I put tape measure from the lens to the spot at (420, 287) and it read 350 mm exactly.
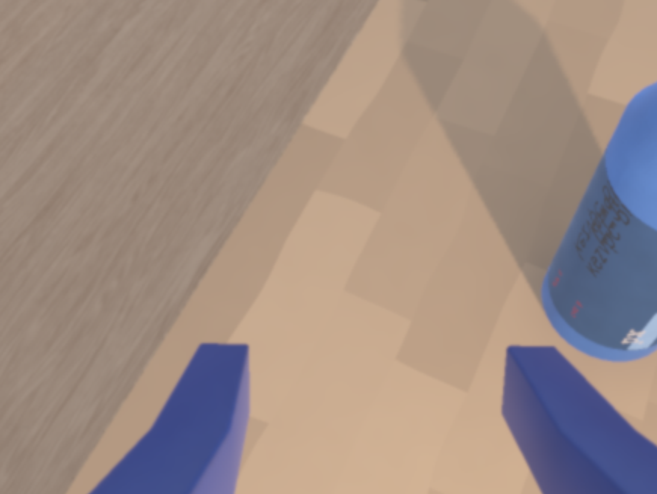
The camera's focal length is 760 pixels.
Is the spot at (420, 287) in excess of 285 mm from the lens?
yes
